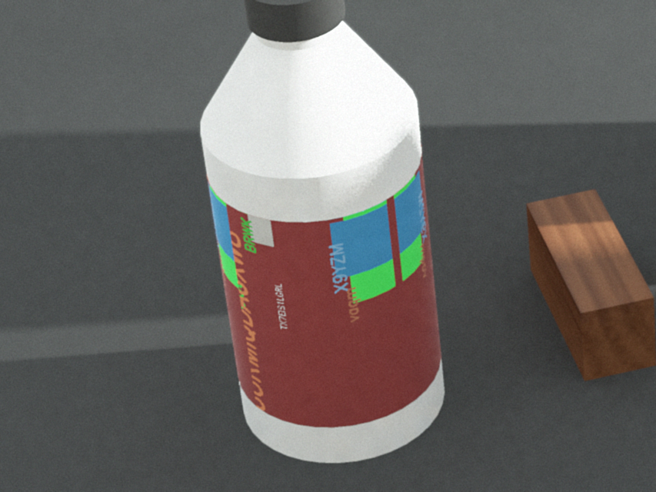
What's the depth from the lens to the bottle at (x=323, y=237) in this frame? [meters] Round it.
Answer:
Around 0.8 m
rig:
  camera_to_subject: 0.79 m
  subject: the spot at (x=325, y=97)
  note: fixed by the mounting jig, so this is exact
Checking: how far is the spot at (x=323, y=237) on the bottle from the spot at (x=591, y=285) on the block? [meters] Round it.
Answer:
Around 0.11 m
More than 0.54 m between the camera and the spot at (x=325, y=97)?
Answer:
Yes
